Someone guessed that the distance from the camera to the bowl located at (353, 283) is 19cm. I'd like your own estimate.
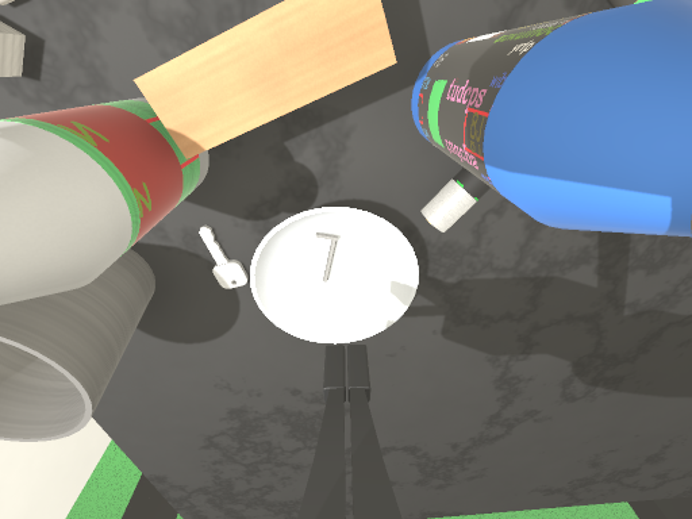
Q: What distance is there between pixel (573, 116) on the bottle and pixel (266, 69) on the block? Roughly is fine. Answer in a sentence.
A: The straight-line distance between pixel (573, 116) on the bottle and pixel (266, 69) on the block is 10cm.
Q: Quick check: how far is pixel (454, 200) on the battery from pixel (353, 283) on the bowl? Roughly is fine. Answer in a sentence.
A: Measured point to point, pixel (454, 200) on the battery and pixel (353, 283) on the bowl are 9cm apart.
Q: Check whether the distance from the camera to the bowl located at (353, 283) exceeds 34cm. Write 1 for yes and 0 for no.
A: 0
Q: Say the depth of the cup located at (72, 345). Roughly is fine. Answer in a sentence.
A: The z-distance from the camera to the cup located at (72, 345) is 14cm.
